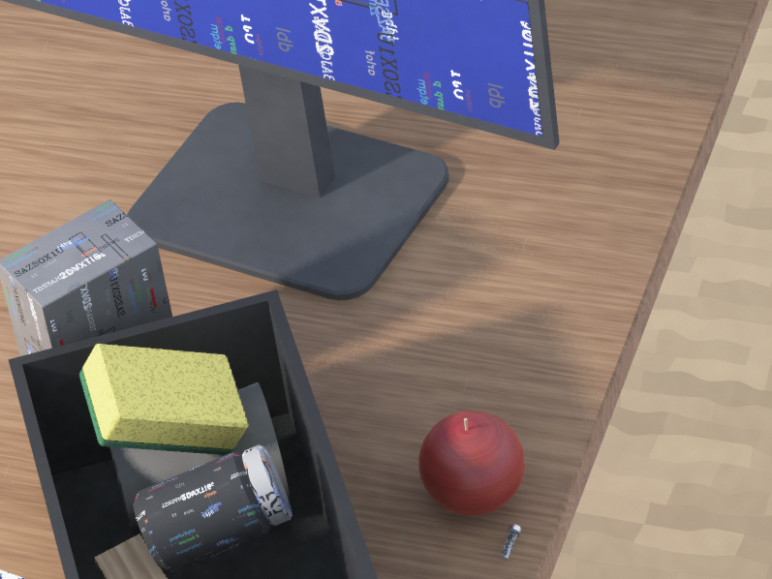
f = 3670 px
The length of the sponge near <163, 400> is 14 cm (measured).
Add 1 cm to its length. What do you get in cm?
15 cm

